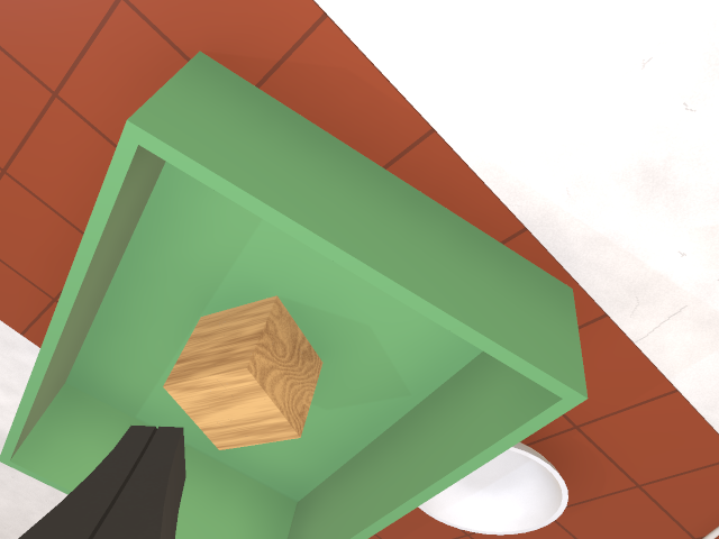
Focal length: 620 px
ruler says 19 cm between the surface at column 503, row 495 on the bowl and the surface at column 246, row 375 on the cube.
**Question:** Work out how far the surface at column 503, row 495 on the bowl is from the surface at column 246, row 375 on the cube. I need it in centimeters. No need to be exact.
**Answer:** 19 cm

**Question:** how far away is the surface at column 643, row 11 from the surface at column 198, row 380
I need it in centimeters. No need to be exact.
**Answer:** about 23 cm

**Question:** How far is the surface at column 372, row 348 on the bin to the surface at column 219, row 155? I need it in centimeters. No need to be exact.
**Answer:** about 15 cm

